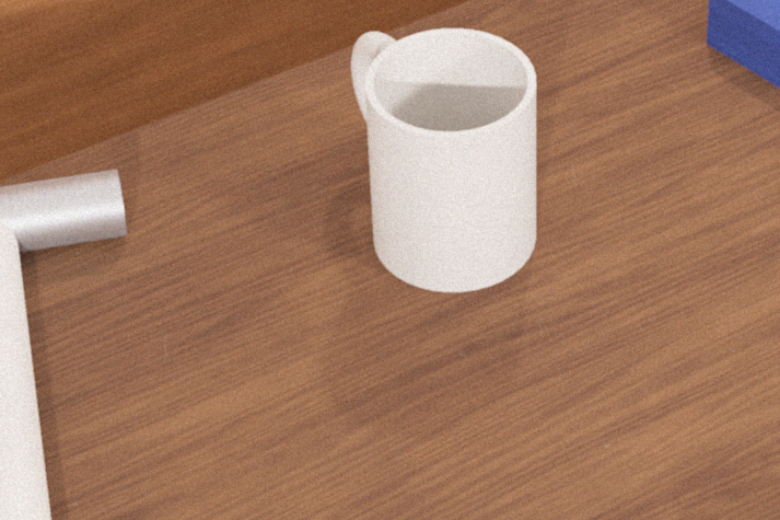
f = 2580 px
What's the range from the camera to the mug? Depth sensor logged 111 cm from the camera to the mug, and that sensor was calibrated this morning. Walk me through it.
Distance from the camera ≈ 111.0 cm (as stated)
So the depth is 111.0 cm.
